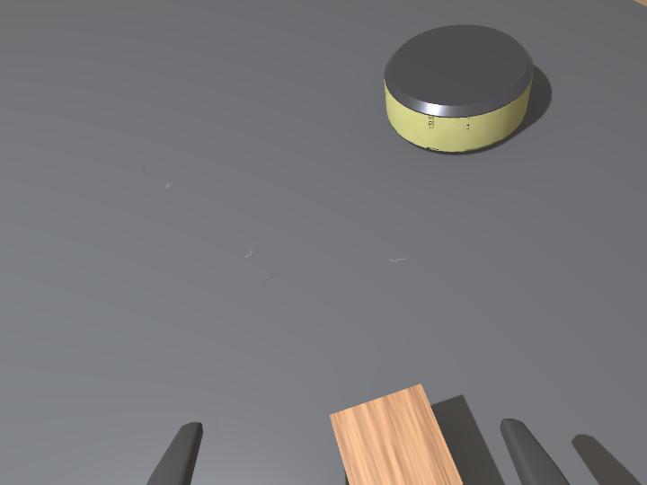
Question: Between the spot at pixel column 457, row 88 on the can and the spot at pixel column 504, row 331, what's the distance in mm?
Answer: 136

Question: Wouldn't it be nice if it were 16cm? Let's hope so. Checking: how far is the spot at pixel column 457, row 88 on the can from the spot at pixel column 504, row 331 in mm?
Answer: 136

